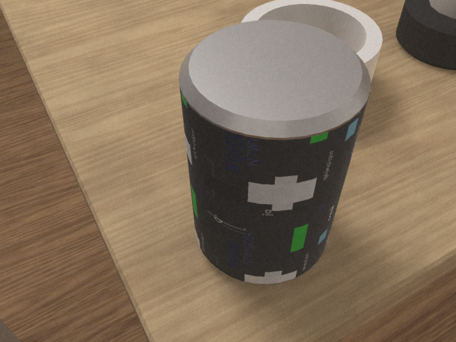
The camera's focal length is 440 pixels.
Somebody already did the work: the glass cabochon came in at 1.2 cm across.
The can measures 6.9 cm across.
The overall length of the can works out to 12.4 cm.
